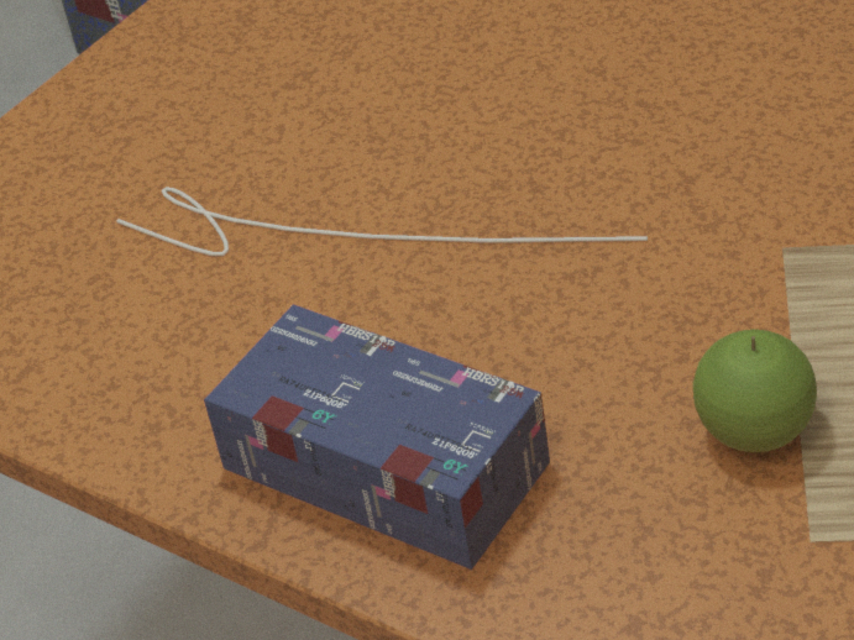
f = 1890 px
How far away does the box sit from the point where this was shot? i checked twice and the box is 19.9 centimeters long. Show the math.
Physical size = 19.9 cm (as stated)
Opposite edges: (232, 369), (529, 490)
Apparent size = √((529 − 232)² + (490 − 369)²) = 321 px
Distance from the camera = focal length × physical size ÷ apparent size = 1890 × 19.9 ÷ 321 = 117.2 cm
